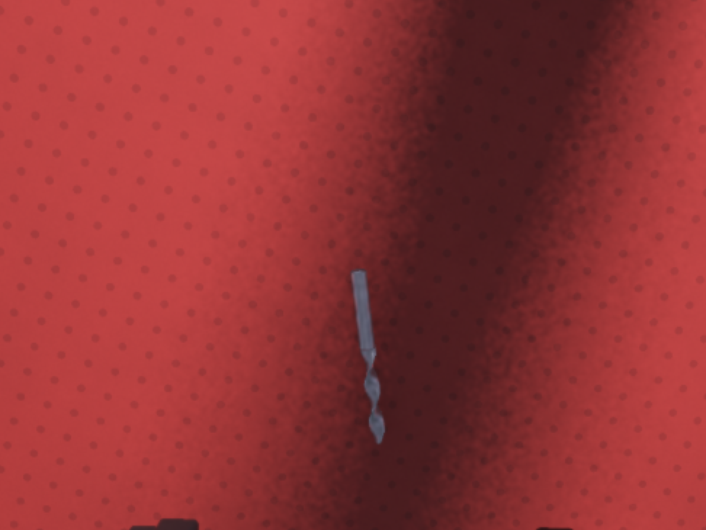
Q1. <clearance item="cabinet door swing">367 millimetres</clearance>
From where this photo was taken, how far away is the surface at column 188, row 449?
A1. 288 millimetres

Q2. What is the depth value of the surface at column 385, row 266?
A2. 274 millimetres

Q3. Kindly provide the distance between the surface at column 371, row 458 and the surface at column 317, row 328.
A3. 48 millimetres

